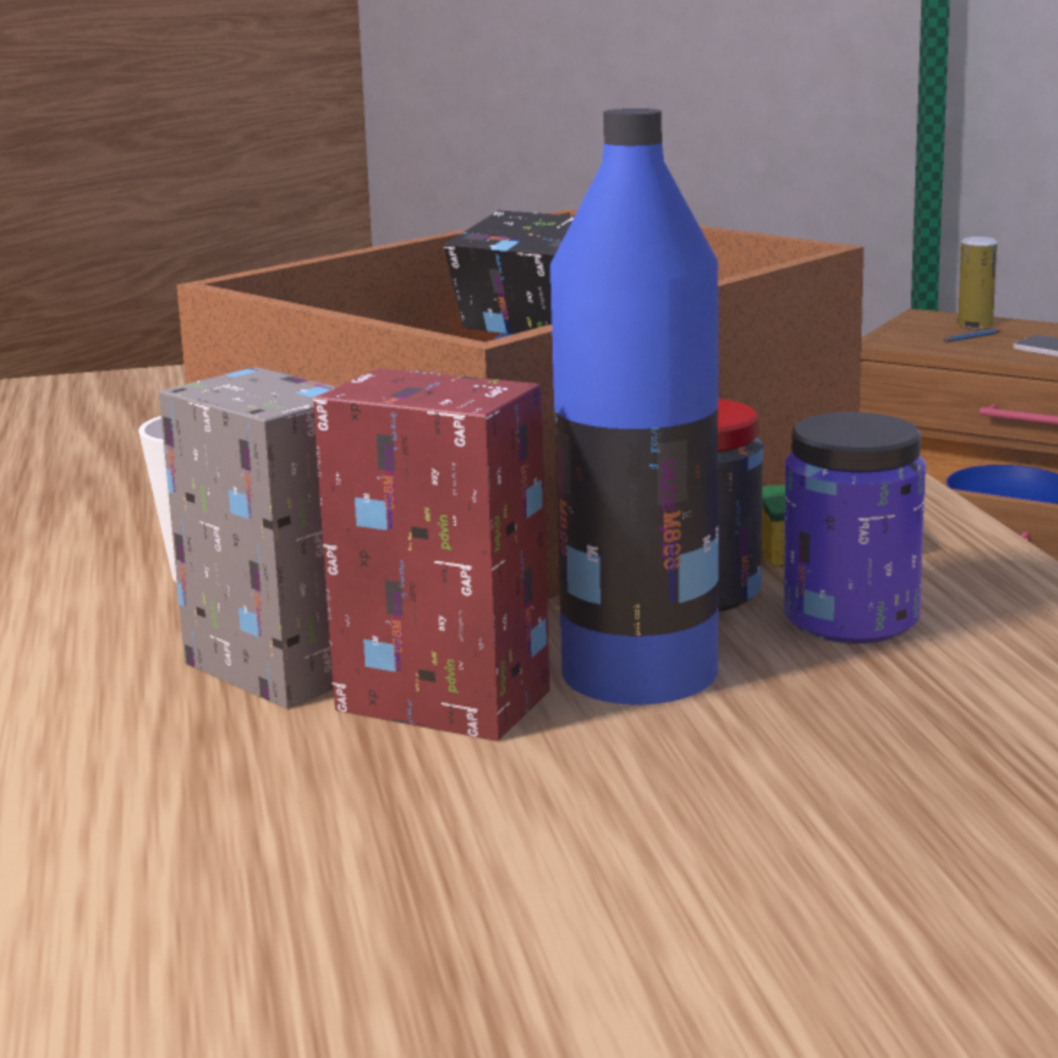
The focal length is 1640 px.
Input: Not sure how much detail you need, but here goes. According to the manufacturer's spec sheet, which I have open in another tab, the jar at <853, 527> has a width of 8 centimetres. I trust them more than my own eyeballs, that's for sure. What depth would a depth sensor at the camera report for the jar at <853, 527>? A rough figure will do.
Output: Approx. 95 centimetres.
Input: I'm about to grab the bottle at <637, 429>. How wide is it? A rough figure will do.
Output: Approx. 9 centimetres.
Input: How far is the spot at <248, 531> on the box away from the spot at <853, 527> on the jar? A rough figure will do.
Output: Approx. 34 centimetres.
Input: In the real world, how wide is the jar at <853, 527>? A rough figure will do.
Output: 8 centimetres.
